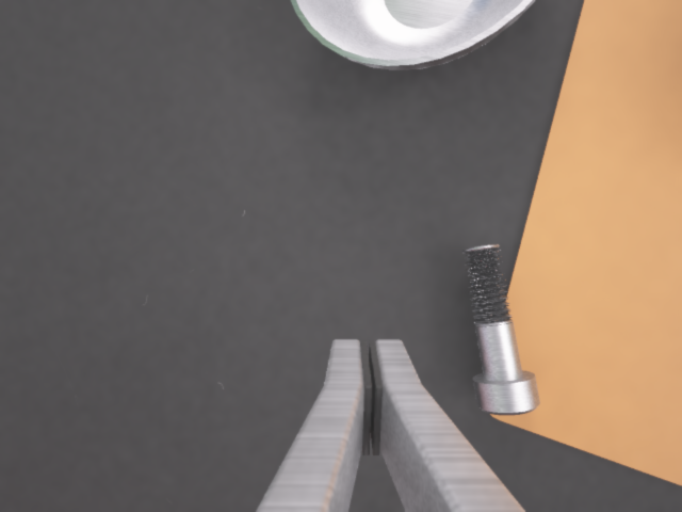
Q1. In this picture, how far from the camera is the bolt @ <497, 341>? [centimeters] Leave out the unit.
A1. 20.7

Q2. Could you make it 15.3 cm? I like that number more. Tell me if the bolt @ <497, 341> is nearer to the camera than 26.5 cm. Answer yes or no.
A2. yes

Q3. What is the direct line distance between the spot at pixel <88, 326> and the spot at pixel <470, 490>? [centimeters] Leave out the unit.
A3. 35.8

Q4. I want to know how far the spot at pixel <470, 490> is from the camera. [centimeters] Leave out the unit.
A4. 7.7

